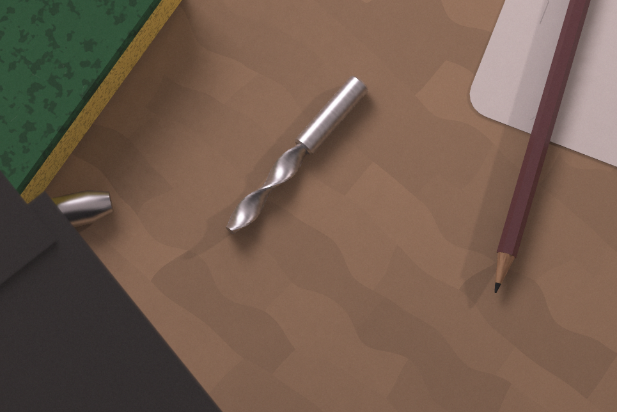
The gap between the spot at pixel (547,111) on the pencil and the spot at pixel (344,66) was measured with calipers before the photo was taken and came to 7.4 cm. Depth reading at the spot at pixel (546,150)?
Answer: 67 cm
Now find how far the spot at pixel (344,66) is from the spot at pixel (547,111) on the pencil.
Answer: 7.4 cm
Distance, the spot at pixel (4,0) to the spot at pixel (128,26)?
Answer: 4.4 cm
